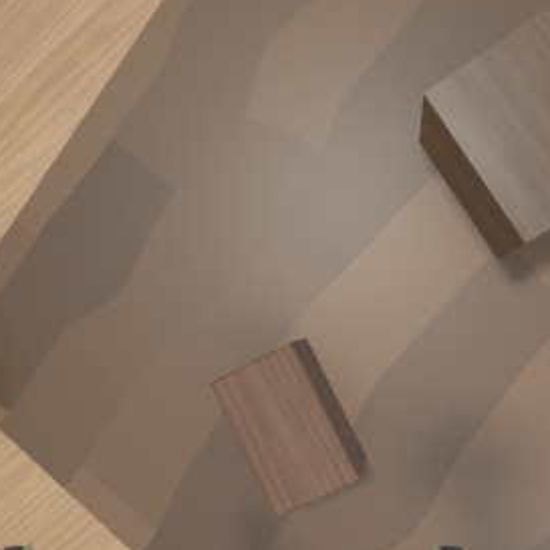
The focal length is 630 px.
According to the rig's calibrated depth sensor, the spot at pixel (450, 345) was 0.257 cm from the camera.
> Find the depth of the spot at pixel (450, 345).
Roughly 0.257 m. The 0.257 cm figure must have the wrong number or unit.
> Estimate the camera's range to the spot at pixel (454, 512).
Roughly 0.252 m
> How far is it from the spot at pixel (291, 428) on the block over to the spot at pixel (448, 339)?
Roughly 0.078 m
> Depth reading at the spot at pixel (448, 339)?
Roughly 0.257 m
